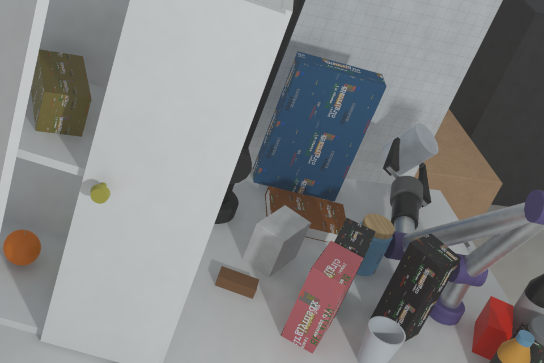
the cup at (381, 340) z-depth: 159 cm
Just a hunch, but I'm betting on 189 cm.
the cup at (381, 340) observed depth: 159 cm
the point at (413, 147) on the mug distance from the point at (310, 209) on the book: 30 cm
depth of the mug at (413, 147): 207 cm
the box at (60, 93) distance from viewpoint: 129 cm
